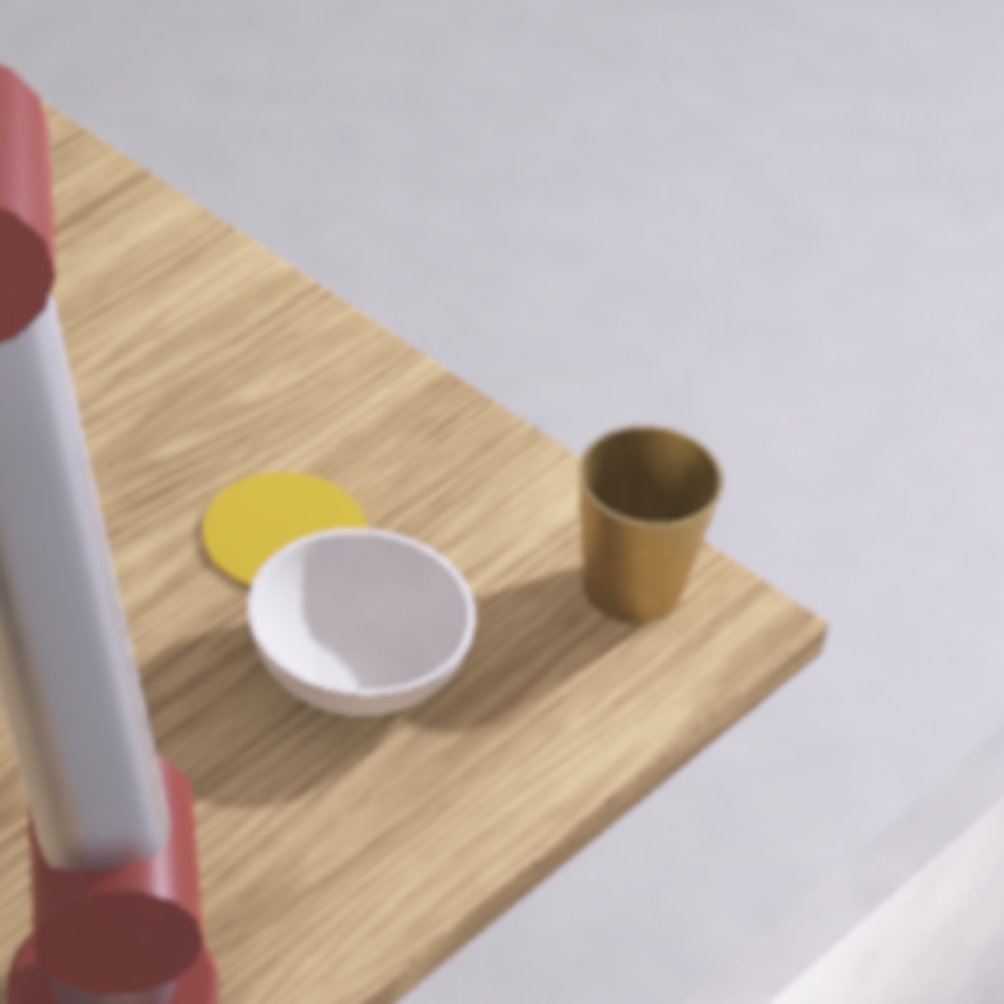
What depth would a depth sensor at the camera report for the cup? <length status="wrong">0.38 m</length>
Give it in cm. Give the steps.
Physical span ~ 11.2 cm
Edge pixels: (650, 428), (650, 620)
Span in pixels = 620 - 428 = 192 px
Focal length ~ 3550 px
Depth = focal length * physical span / span in pixels = 3550 * 11.2 / 192 = 207.1 cm
